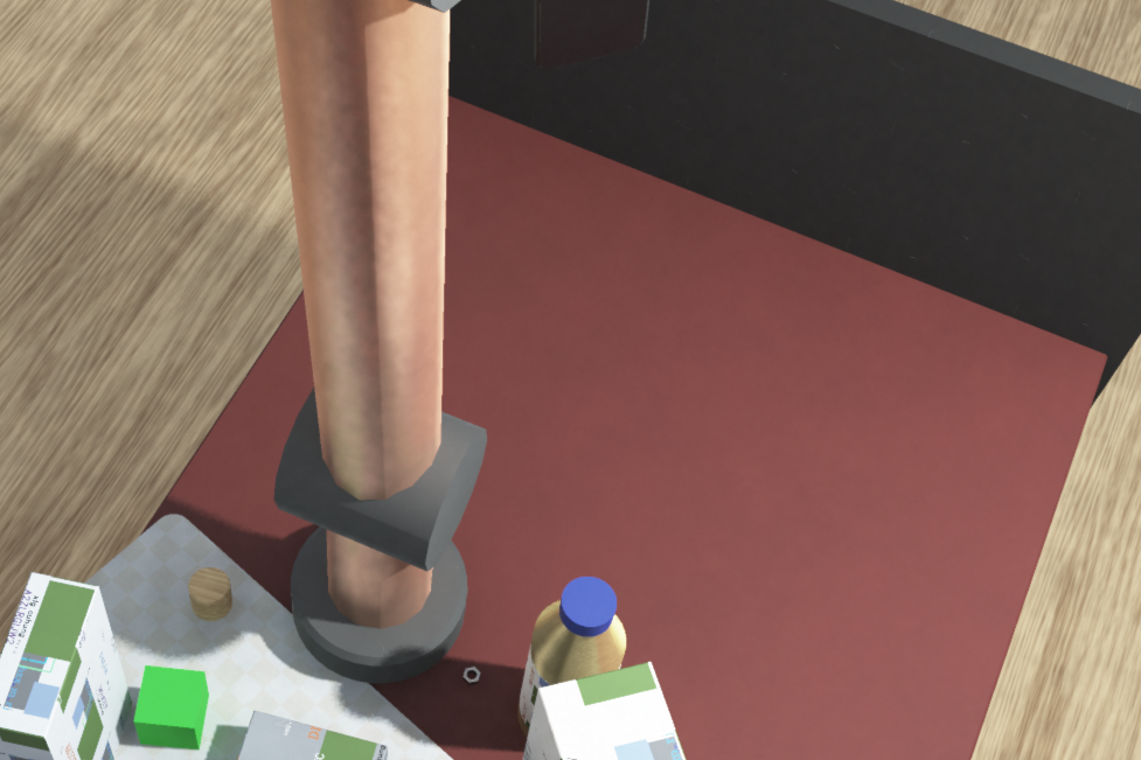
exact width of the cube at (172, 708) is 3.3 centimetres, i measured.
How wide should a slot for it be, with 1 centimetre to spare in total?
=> 4.3 centimetres
